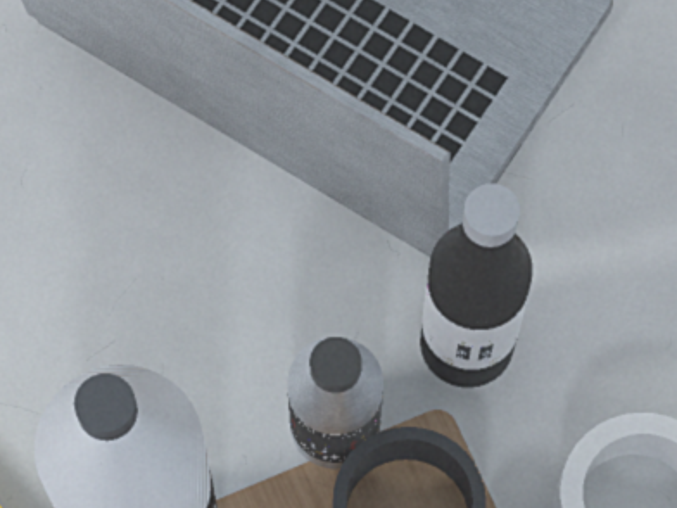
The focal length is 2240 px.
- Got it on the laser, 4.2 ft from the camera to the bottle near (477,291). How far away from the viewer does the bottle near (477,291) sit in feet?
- 4.2 ft
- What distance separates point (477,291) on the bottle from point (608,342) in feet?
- 0.6 ft
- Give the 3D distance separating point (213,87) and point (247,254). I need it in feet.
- 0.4 ft
